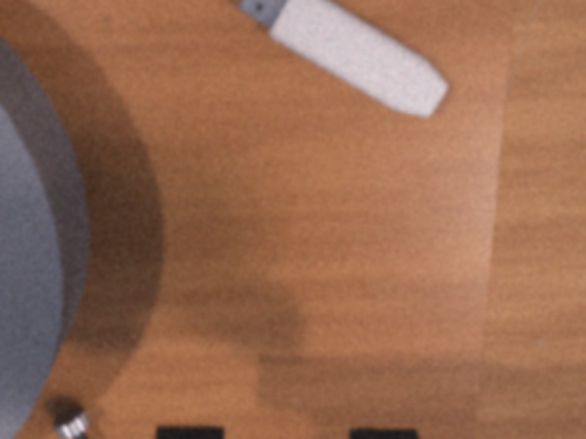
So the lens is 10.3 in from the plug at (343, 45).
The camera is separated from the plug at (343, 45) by 10.3 in.
